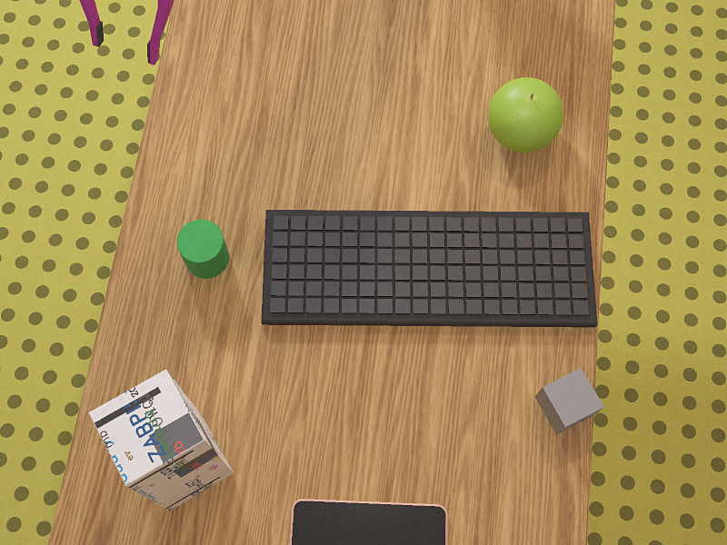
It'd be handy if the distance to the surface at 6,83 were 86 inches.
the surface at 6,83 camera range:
86.8 inches
